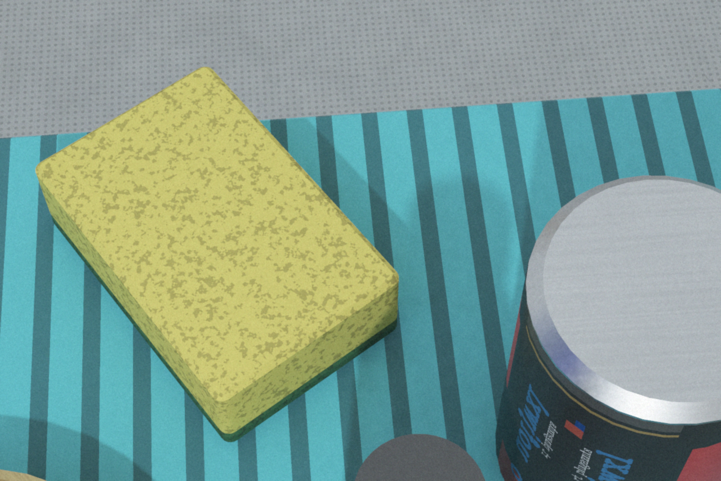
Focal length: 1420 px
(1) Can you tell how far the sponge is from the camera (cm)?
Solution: 46.1 centimeters.
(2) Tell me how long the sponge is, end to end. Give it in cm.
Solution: 11.5 centimeters.
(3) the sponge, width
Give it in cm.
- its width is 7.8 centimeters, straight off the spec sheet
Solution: 7.8 centimeters.
